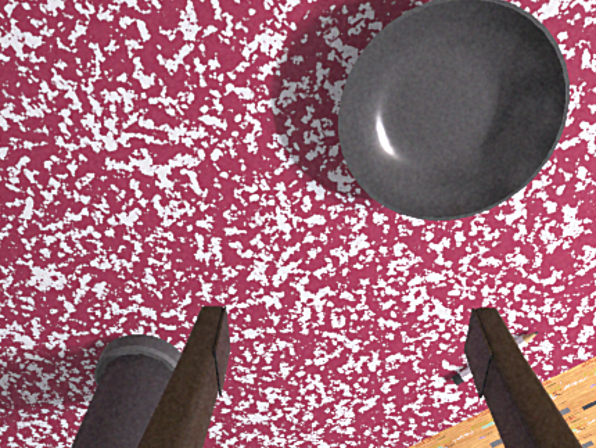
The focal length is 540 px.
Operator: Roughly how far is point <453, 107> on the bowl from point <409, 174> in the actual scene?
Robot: 62 mm.
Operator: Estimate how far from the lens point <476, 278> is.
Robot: 511 mm.
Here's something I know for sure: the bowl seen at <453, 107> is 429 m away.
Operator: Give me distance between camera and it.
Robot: That 429 m doesn't fit this picture. I'd estimate 429 mm.
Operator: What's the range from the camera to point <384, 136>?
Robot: 438 mm.
